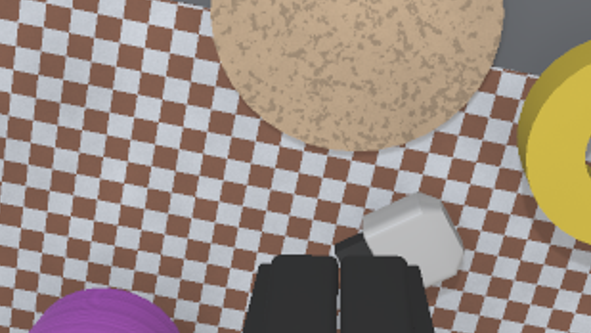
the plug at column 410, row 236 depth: 360 mm.
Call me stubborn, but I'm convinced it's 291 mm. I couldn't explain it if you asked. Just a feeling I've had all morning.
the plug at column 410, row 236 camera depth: 360 mm.
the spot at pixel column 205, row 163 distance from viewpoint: 370 mm.
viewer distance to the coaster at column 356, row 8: 341 mm.
